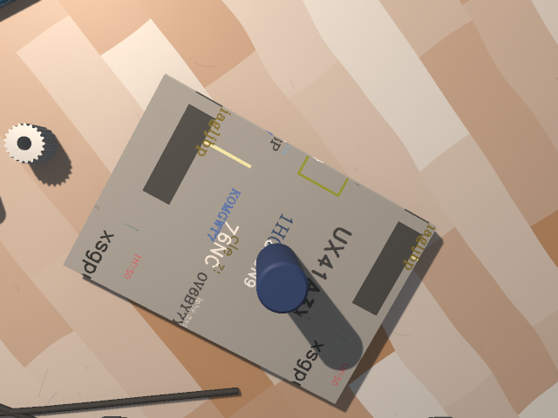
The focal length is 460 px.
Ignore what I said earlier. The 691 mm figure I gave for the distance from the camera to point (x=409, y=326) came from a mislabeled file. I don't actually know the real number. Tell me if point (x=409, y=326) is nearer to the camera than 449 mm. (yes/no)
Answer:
yes
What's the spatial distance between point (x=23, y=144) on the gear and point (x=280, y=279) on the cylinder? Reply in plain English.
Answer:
I get 172 mm.
